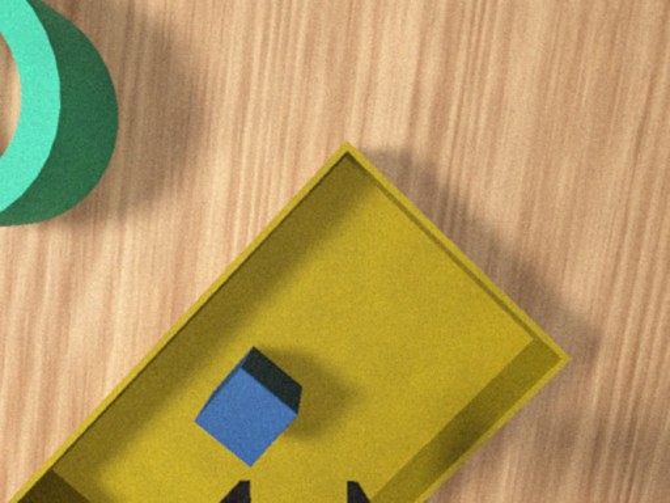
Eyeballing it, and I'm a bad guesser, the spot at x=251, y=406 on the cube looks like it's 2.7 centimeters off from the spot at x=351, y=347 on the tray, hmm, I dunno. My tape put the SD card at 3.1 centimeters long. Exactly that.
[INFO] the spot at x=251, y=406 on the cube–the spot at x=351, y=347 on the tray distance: 5.5 centimeters
